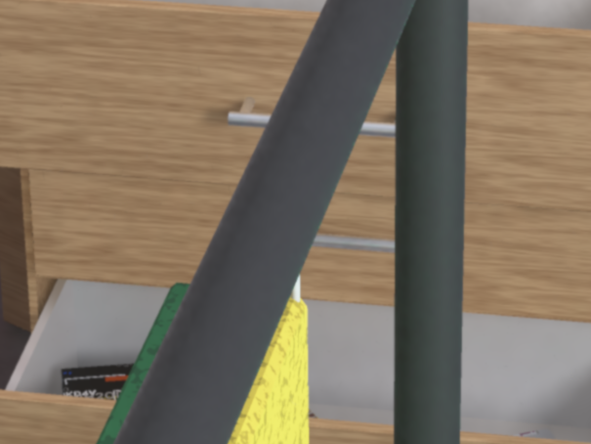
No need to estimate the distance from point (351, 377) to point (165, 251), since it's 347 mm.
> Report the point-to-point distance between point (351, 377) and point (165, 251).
347 mm
